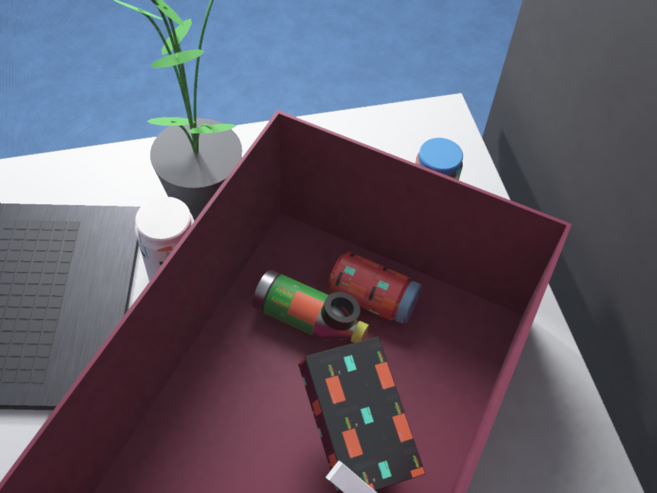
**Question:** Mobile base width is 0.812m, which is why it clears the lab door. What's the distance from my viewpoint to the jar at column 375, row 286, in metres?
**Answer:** Approx. 1.065 metres

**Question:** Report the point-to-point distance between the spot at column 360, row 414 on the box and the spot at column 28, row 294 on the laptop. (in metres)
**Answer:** Approx. 0.513 metres

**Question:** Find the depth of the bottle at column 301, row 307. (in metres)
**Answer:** Approx. 1.049 metres

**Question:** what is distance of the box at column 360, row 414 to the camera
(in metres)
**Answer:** Approx. 0.905 metres

